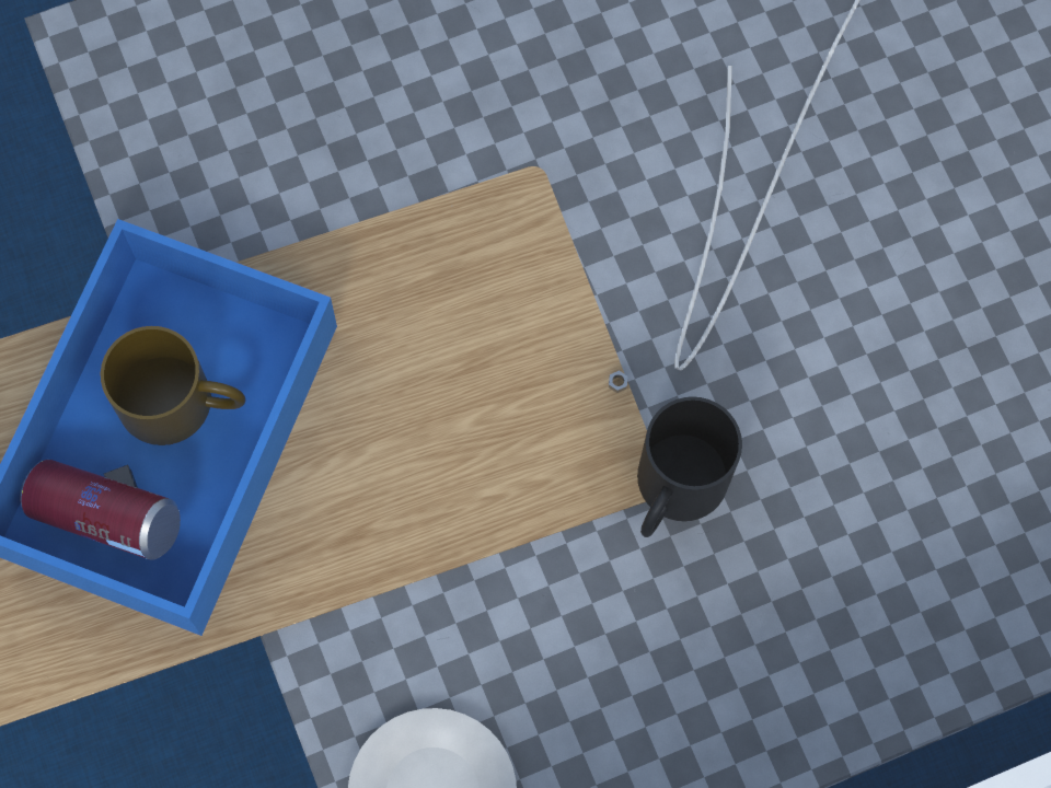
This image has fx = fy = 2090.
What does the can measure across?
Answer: Probably around 5 cm.
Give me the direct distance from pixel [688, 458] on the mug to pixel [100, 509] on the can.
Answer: Estimated: 51 cm.
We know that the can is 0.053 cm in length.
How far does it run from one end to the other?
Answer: About 14 cm, going by the photo. Is 0.053 cm a typo?
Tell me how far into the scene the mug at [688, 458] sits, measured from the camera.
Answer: I'd estimate 183 cm.
